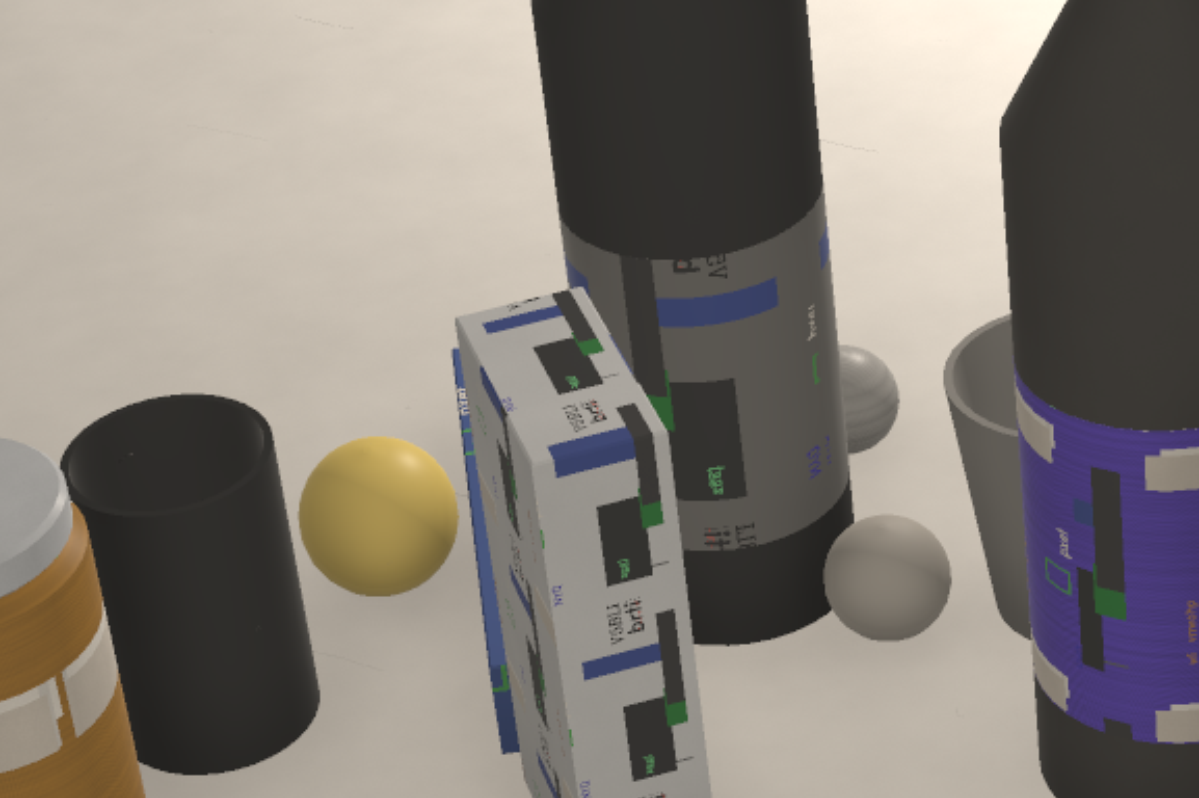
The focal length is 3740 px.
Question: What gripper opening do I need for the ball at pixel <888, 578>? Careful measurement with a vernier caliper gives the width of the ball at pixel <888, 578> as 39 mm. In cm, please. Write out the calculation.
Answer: Real size = 3.9 cm (from the question)
No estimate is needed, so the answer is 3.9 cm.
